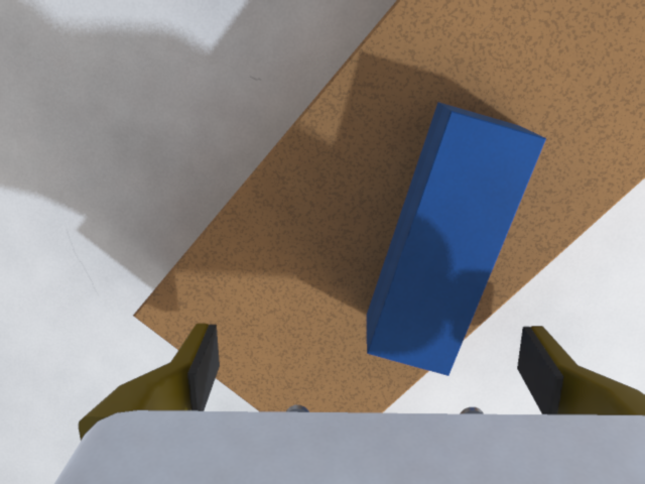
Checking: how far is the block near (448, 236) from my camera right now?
14.1 cm

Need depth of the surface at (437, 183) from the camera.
13.7 cm

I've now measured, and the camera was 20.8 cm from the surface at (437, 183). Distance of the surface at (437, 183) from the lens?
20.8 cm

